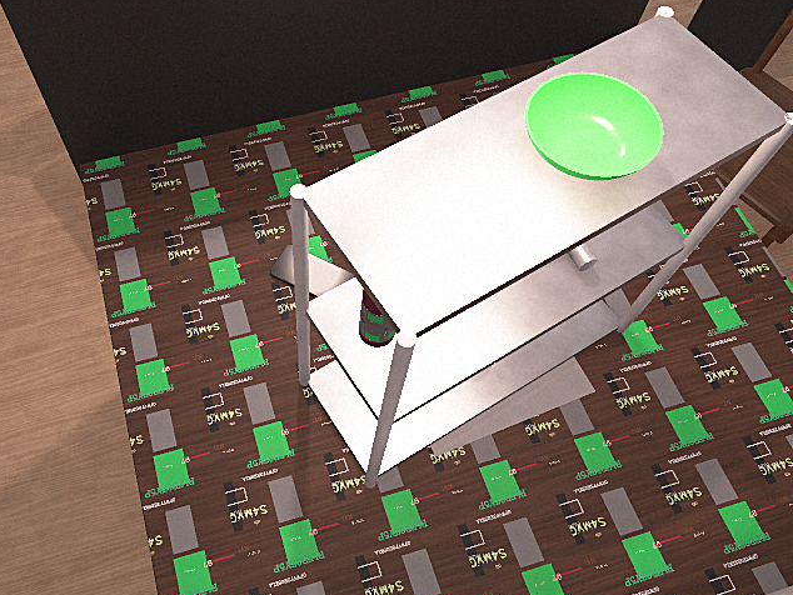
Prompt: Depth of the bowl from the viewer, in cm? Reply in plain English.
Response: Maybe 79.4 cm.

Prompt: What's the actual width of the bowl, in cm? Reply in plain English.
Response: It measures about 13.3 cm.

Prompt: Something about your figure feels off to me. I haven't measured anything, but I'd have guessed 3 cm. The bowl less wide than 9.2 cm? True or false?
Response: False.

